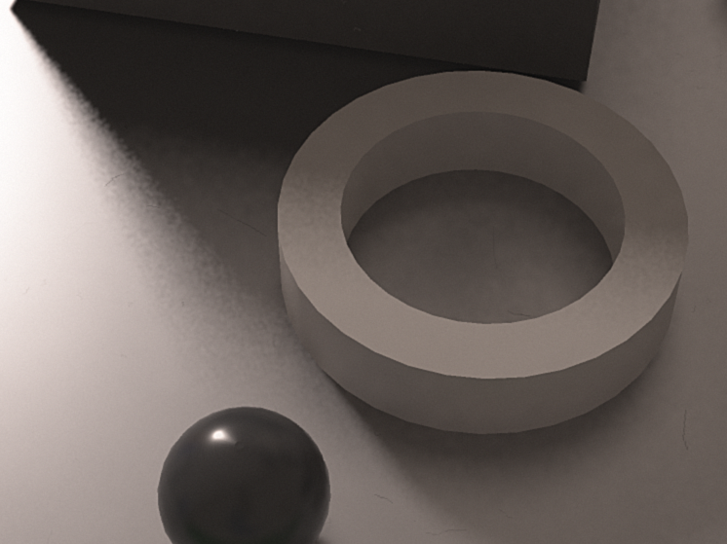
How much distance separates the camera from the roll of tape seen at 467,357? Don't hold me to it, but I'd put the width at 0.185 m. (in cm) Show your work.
Real size ≈ 10.6 cm
Edges: (280, 252), (685, 252)
Size in the image = 685 - 280 = 405 px
Focal length ≈ 1570 px
Distance from the camera = focal length × real size / size in the image = 1570 × 10.6 / 405 = 41.1 cm
